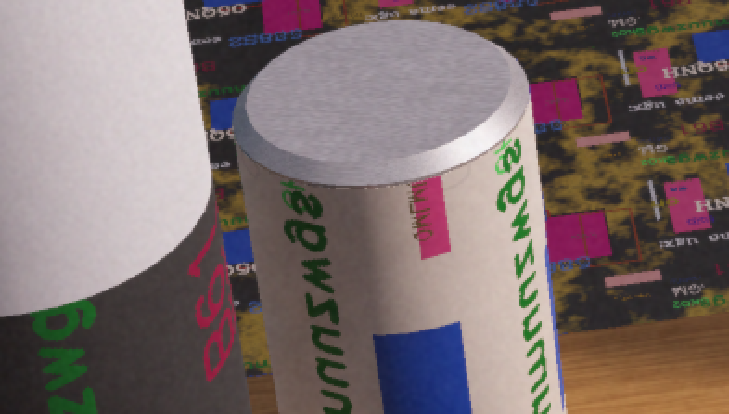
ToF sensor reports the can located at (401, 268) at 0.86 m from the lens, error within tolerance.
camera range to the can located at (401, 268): 0.86 m
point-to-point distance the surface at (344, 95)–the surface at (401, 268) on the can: 0.04 m
